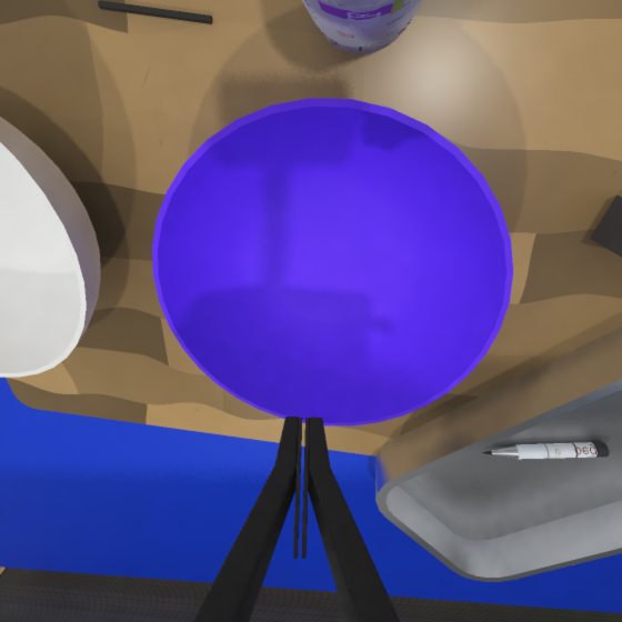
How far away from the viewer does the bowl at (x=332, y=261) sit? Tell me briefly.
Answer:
226 mm from the camera.
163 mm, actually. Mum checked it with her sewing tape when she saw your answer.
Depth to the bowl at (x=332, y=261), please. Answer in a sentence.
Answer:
The depth is 163 mm.
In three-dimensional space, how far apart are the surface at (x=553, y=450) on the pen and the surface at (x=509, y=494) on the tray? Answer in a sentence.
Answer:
I get 52 mm.
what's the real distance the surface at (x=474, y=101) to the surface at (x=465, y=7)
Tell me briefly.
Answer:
Straight line: 28 mm.
